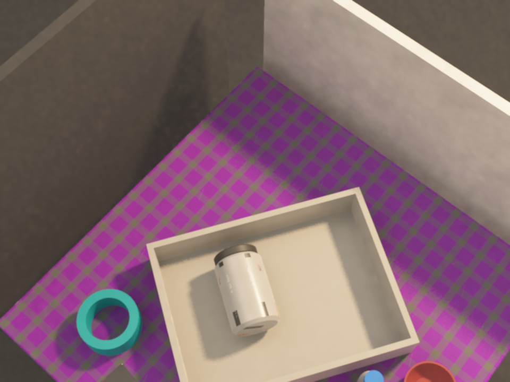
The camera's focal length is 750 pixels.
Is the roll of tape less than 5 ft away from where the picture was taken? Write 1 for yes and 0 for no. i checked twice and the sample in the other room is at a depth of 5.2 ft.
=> 1
